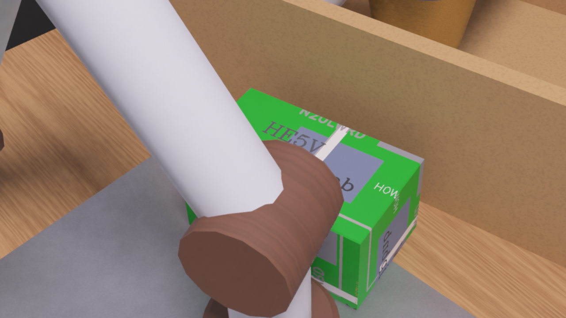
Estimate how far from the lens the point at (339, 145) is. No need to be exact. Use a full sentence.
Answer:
The range from the camera to the point at (339, 145) is 20in.
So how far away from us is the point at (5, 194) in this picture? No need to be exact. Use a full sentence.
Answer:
The z-distance from the camera to the point at (5, 194) is 22in.
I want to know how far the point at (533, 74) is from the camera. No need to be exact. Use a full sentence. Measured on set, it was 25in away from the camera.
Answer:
Relative to the camera, the point at (533, 74) sits at a depth of 25in.
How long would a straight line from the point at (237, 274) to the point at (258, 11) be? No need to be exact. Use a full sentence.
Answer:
Going straight from the point at (237, 274) to the point at (258, 11) covers 9in.
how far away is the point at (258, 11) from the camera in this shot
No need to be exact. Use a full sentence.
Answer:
In camera coordinates, the point at (258, 11) has a depth of 21in.
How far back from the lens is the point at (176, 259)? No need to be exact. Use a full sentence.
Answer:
The z-distance from the camera to the point at (176, 259) is 21in.
